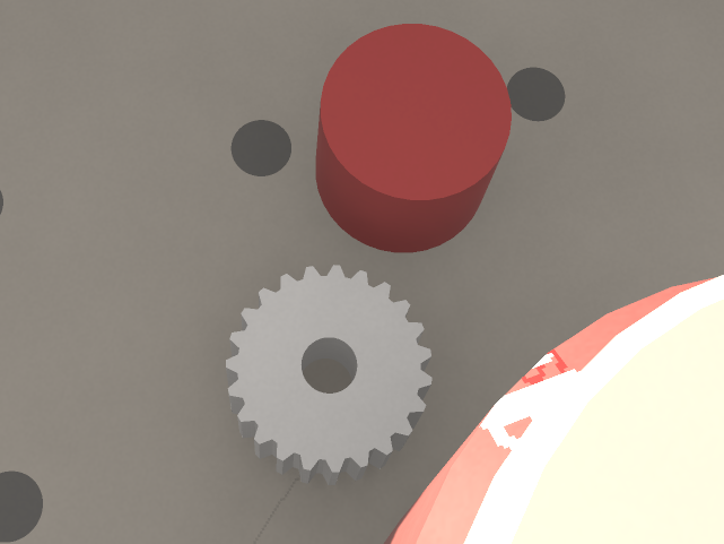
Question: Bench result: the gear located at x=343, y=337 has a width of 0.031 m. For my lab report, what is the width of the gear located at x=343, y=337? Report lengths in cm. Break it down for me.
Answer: Real size = 3.1 cm (given)
There's nothing to calculate: the width is 3.1 cm.
